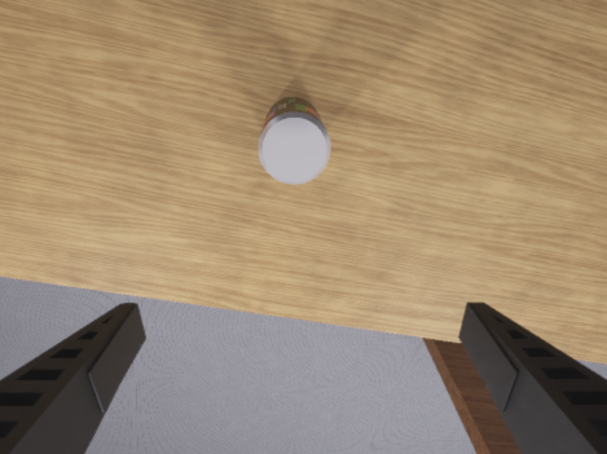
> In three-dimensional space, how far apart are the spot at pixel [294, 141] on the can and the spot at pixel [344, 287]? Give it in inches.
About 11 in.
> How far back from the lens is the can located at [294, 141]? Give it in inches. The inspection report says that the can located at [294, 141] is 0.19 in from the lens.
0.19 in can't be right. It looks like about 12 in.
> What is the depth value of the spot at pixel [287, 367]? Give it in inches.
About 72 in.
